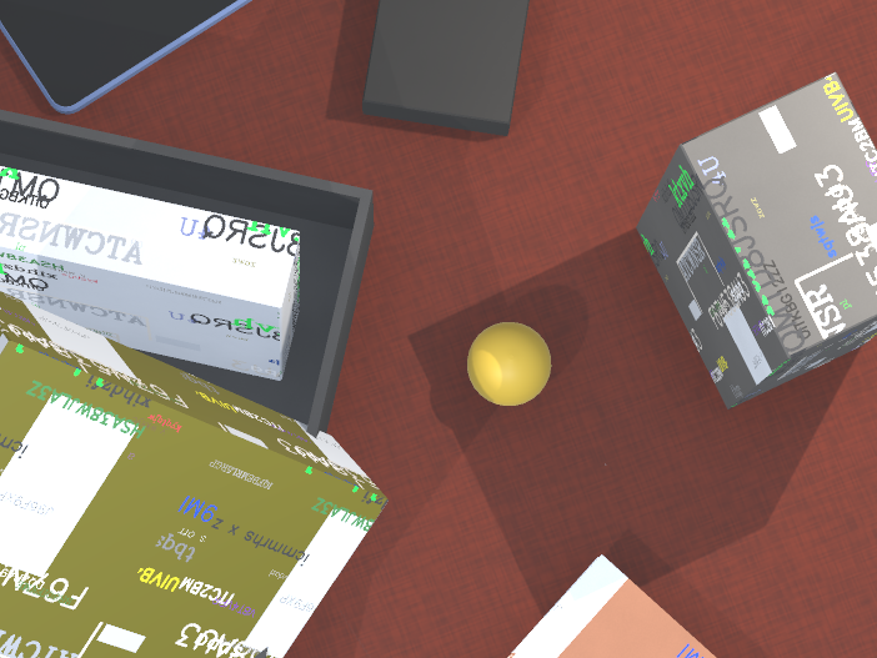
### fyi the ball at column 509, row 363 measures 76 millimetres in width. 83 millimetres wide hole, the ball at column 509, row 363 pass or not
Yes

